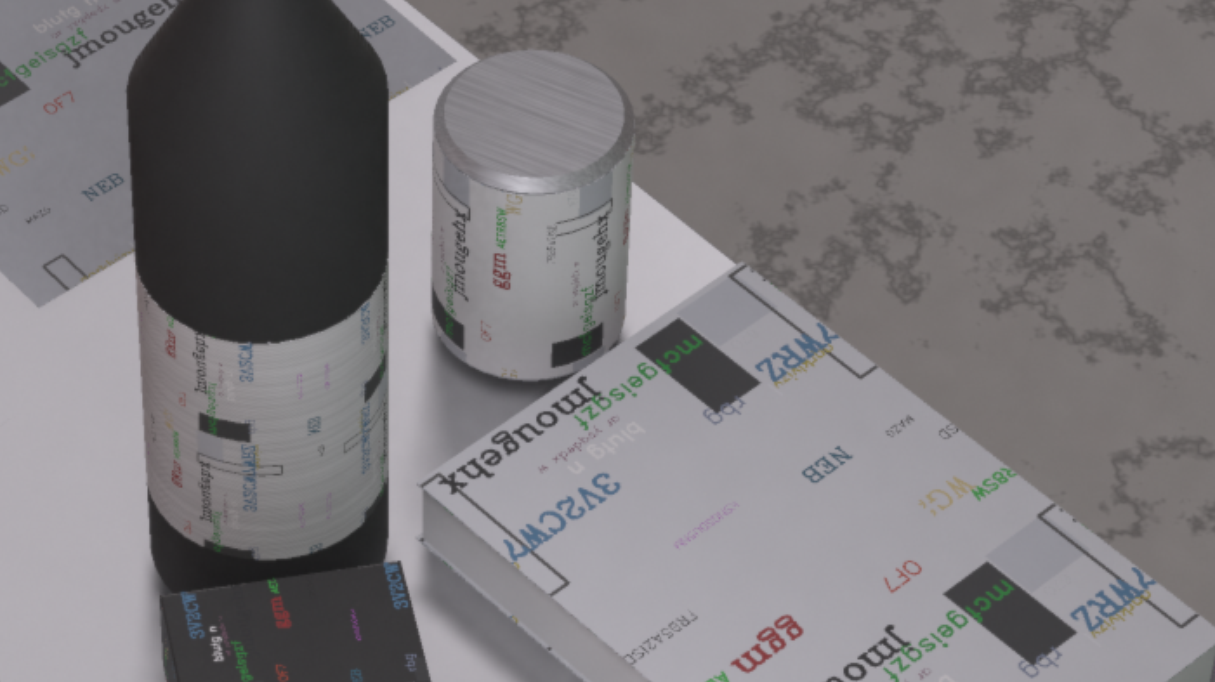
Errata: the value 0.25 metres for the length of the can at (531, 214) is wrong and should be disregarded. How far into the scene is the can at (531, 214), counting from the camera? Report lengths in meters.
It's roughly 1.87 m from the lens.

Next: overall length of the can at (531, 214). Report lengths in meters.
I'd put the can at (531, 214) at 0.13 m.

